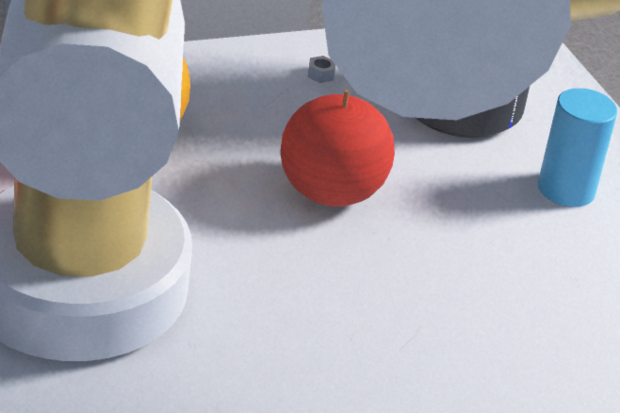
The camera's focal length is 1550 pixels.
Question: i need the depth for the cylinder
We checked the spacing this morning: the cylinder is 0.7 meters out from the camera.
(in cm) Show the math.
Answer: Distance from the camera = 70.0 cm (from the question)
Answer: 70.0 cm
